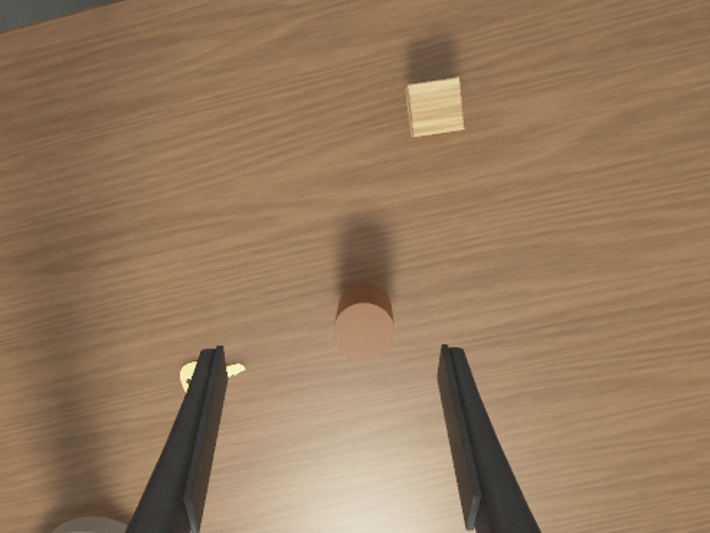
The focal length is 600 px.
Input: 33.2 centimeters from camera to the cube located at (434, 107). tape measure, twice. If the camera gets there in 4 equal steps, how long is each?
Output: 8.3 centimeters.
